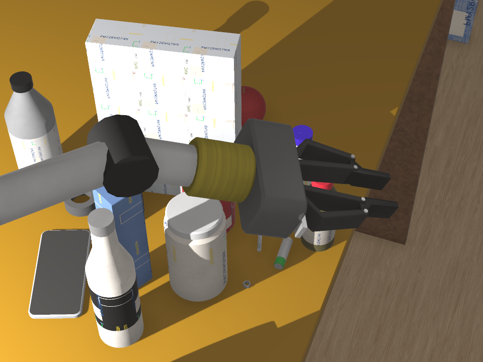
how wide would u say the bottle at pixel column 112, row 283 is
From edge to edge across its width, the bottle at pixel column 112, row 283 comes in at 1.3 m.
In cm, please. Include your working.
1.3 m can't be right, so I'll go by the picture.
Distance ≈ 112.2 cm
Edge pixels: (88, 282), (135, 272)
Size in pixels = √((135 - 88)² + (282 - 272)²) = 48 px
Focal length ≈ 920 px
True size = distance × size in pixels / focal length = 112.2 × 48 / 920 = 5.9 cm
